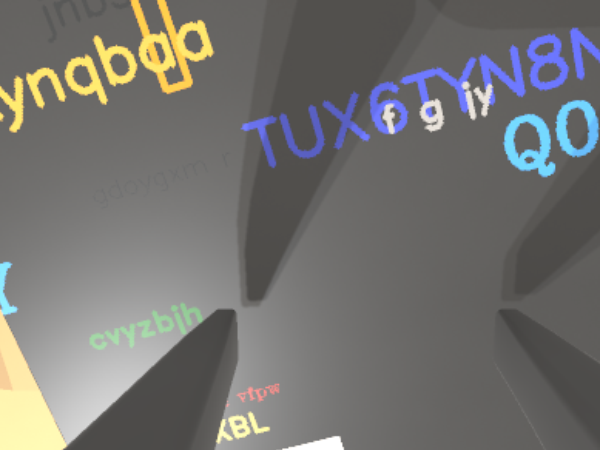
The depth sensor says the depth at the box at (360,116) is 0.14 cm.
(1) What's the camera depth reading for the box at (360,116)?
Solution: 0.14 cm can't be right. It looks like about 0.138 metres.
